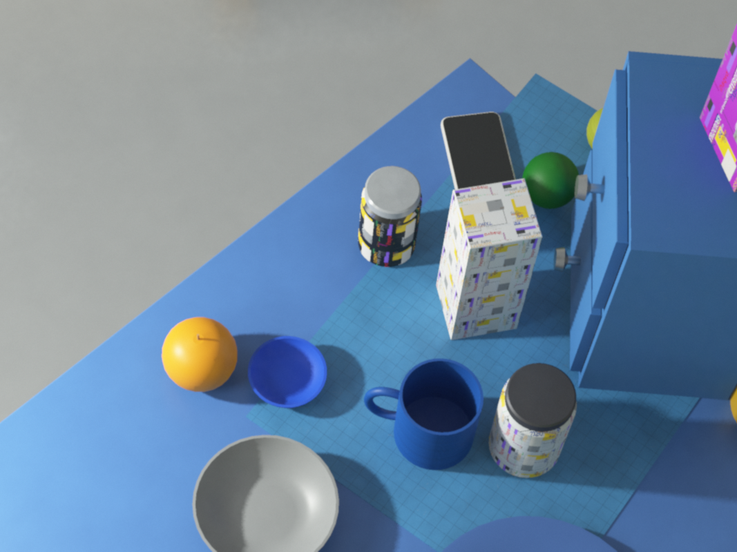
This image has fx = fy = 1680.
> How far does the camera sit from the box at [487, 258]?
1.74 m
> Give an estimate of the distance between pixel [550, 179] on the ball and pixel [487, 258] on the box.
0.23 m
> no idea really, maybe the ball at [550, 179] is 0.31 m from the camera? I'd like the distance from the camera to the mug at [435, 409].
1.85 m
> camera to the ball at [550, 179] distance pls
1.93 m
